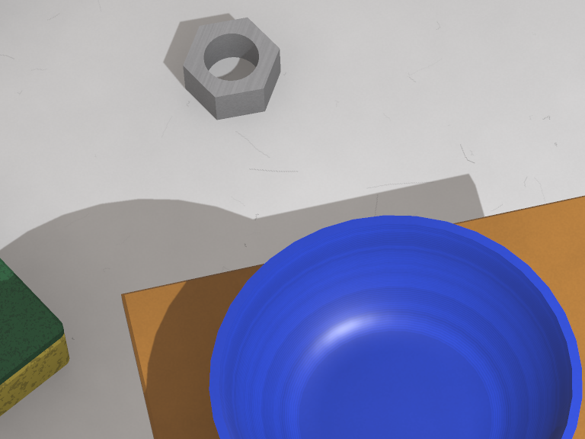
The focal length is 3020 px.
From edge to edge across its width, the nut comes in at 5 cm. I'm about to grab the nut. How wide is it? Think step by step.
Actual size ≈ 5.0 cm, as given
There's nothing to calculate: the width is 5.0 cm.
